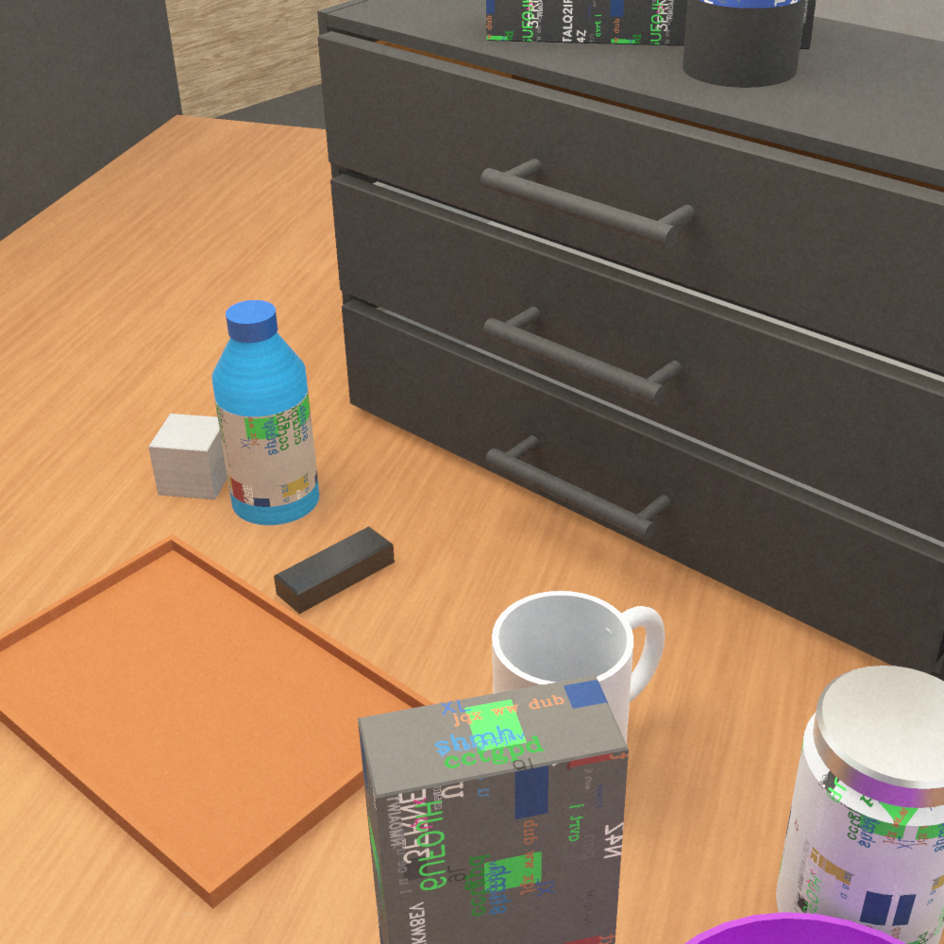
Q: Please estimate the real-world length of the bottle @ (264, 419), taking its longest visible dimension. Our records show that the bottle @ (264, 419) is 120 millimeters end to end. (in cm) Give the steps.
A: Physical size = 12.0 cm, as given
So the length is 12.0 cm.
